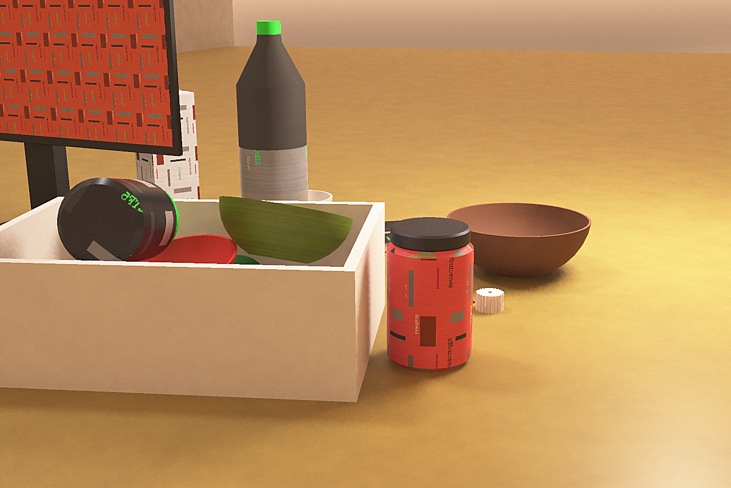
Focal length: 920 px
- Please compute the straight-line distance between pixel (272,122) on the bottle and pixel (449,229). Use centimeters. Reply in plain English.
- ~37.5 cm
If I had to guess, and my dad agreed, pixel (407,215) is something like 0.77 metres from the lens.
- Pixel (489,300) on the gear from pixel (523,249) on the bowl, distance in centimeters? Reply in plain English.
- Straight line: 10.3 cm.
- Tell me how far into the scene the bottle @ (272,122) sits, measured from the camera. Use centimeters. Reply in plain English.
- Estimated at 114.7 cm.
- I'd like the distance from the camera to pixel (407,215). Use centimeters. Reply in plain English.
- Somewhere near 147.4 cm.
